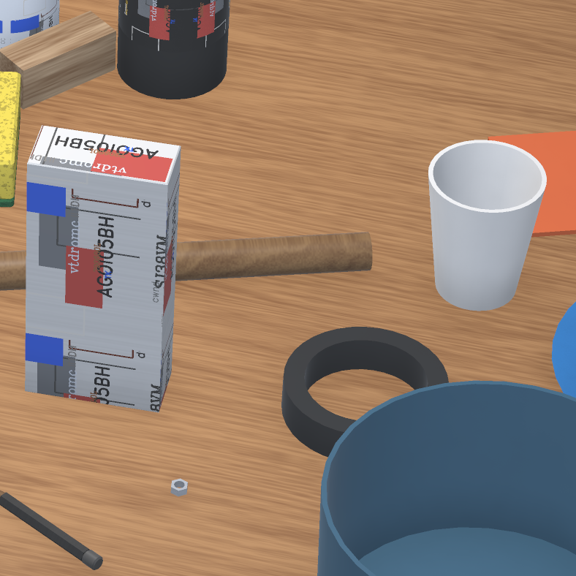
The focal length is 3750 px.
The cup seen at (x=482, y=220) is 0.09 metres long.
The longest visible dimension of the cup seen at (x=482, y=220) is 0.09 metres.
